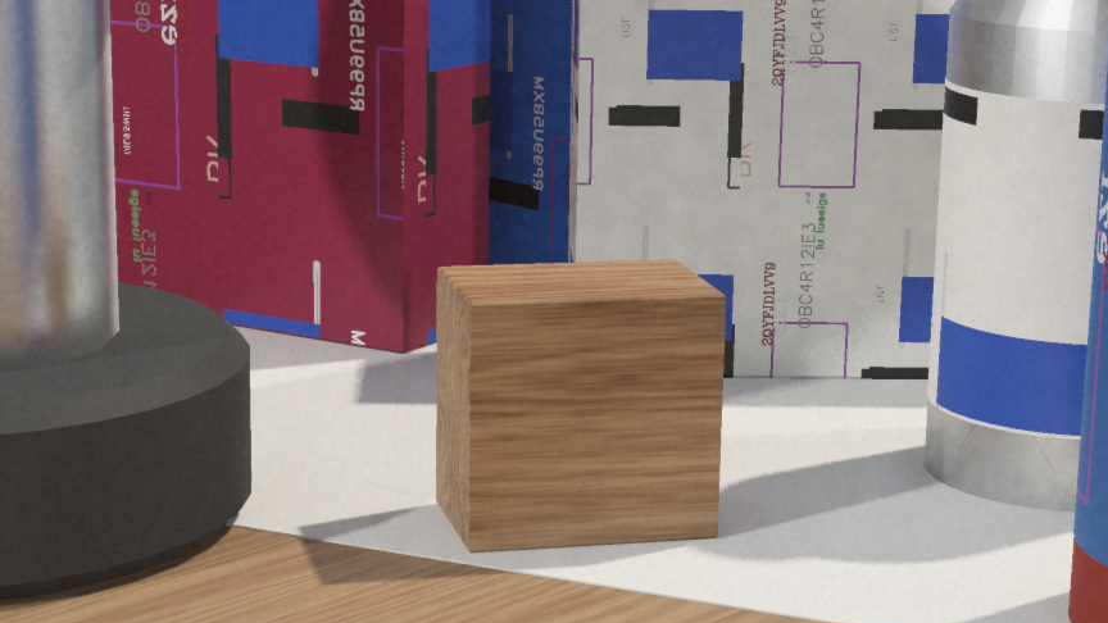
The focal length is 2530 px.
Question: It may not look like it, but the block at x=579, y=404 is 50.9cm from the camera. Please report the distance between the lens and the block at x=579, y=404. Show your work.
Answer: Depth: about 50.9 cm, as given
So the depth is 50.9 cm.
